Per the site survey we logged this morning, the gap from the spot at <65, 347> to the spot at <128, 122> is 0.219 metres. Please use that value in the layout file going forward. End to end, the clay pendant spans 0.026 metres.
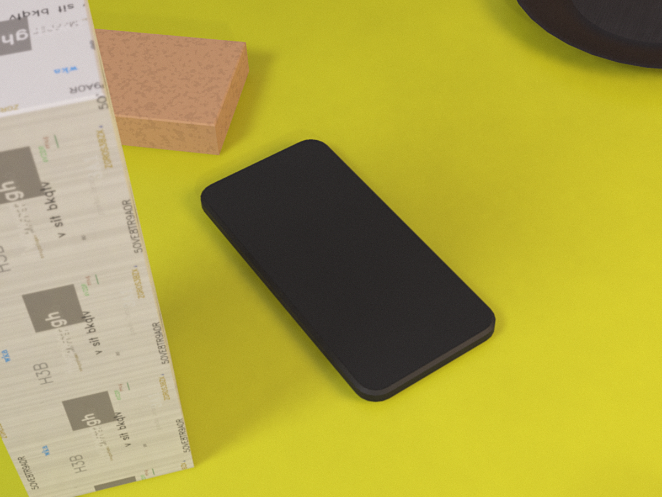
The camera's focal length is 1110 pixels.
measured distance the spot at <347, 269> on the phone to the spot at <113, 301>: 0.167 metres
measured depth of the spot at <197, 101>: 0.579 metres
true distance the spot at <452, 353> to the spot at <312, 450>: 0.075 metres
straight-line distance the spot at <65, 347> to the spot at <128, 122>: 0.219 metres
